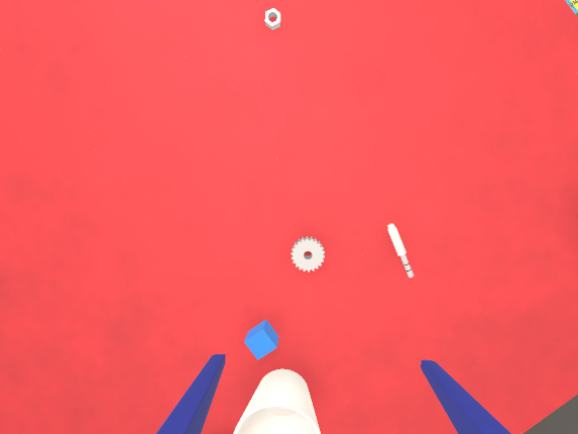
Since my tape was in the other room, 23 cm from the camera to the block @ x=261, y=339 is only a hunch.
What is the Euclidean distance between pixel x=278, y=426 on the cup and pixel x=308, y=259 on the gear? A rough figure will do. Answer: approx. 21 cm
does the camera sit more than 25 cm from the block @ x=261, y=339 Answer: yes
